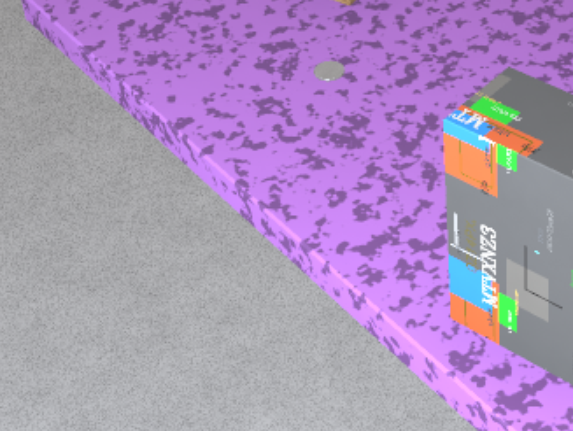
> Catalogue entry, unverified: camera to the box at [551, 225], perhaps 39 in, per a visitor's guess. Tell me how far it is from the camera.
About 34.7 in
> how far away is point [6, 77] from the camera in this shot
About 110.9 in
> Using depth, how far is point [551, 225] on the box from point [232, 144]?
About 13 in
